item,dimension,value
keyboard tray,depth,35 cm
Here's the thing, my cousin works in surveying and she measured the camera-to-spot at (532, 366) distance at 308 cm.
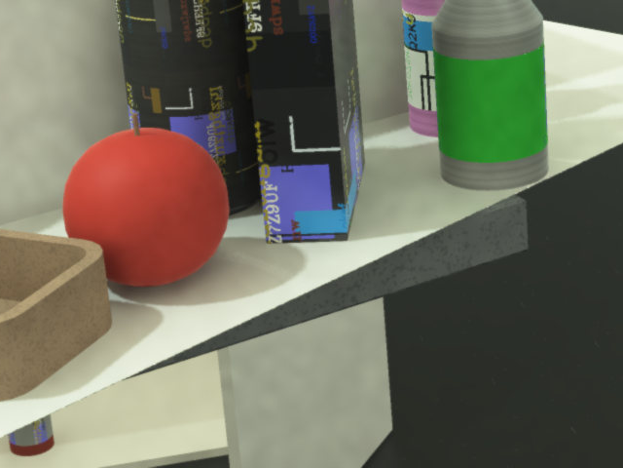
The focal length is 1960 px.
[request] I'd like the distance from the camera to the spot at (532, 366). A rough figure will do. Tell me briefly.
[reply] Using the given value, 308 cm.
